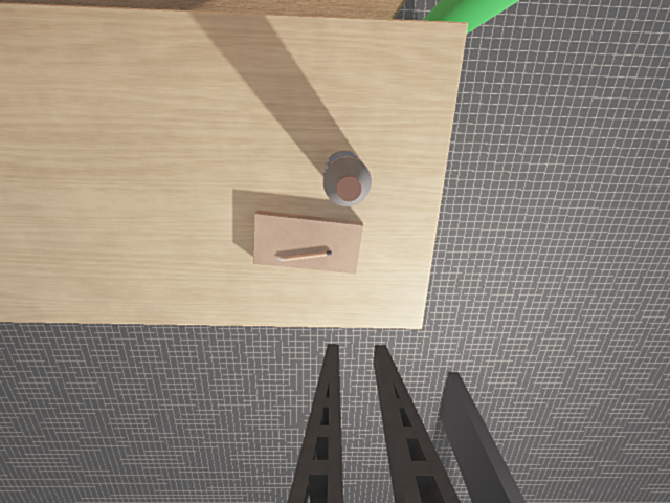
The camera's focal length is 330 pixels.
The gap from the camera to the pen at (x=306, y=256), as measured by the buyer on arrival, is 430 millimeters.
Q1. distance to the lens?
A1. No need to estimate: it's 430 millimeters.

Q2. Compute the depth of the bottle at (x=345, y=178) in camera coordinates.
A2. 299 millimeters.

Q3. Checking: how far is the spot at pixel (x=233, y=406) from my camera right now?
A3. Depth: 1332 millimeters.

